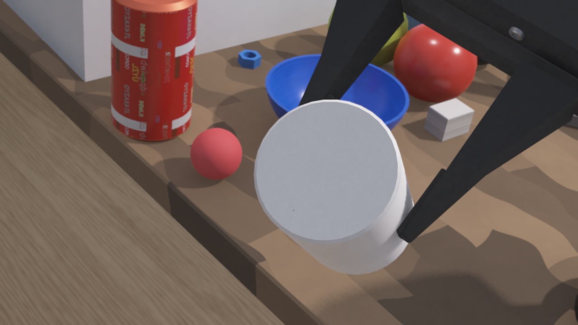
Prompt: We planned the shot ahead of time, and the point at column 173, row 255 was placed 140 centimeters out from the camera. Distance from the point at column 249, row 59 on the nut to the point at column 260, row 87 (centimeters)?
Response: 3.2 cm

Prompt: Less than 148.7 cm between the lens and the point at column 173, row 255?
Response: yes

